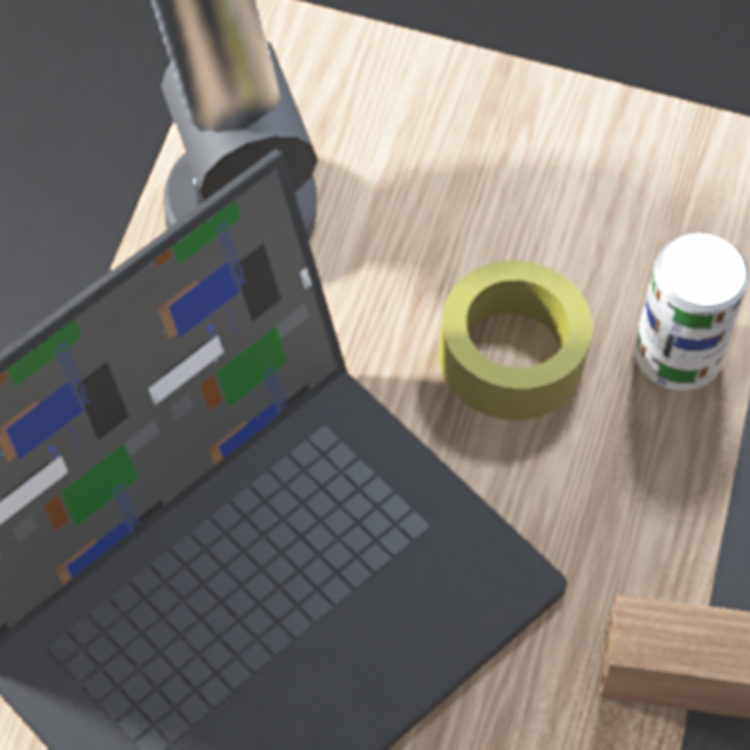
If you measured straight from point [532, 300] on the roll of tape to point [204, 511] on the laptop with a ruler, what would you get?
I'd say 30 cm.
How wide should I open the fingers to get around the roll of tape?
Probably around 11 cm.
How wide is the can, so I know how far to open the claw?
I'd estimate 6 cm.
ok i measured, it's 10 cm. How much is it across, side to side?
10 cm wide.
